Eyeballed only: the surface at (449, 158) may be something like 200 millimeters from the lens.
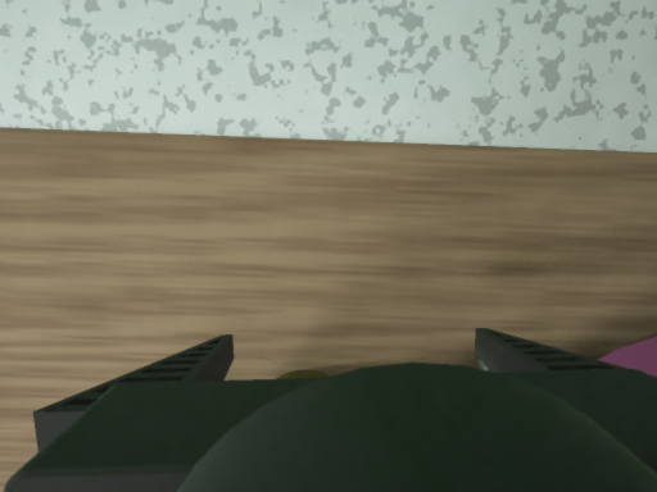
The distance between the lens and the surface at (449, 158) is 193 millimeters.
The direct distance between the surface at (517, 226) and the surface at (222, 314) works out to 166 millimeters.
